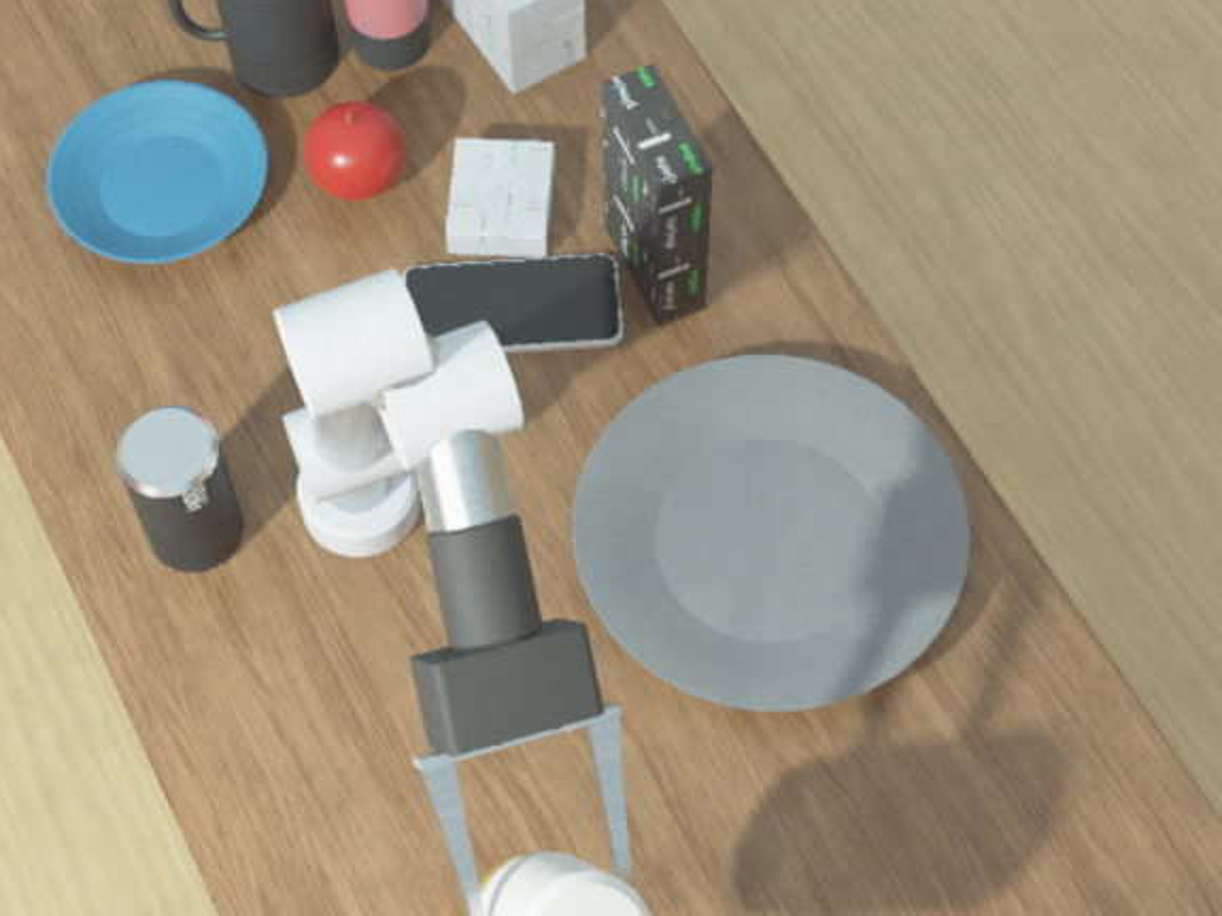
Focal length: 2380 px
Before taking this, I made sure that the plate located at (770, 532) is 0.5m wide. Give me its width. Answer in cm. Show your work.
Actual span: about 50.0 cm (your figure)
Answer: 50.0 cm
